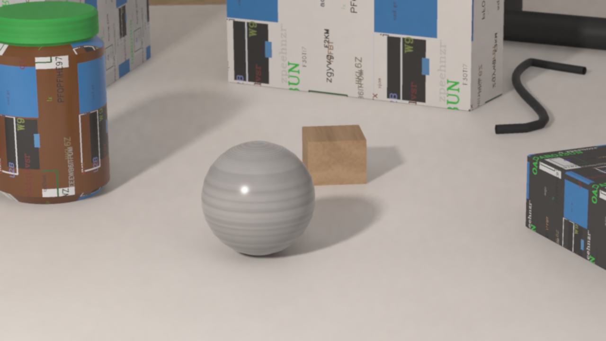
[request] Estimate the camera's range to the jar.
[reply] Seen from the camera, the jar lies at a depth of 951 millimetres.
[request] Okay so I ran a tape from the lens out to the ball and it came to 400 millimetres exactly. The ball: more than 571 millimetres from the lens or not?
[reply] no
